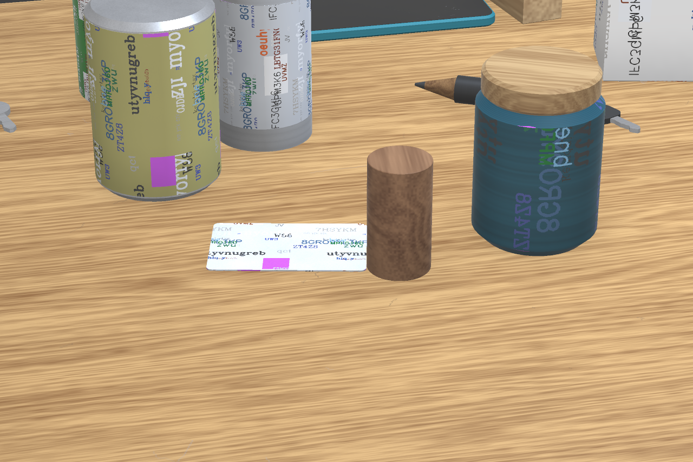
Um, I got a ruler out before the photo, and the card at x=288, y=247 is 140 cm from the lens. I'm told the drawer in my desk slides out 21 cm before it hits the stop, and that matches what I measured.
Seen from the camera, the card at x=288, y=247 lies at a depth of 140 cm.
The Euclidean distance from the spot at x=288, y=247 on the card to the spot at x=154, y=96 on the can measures 16 cm.
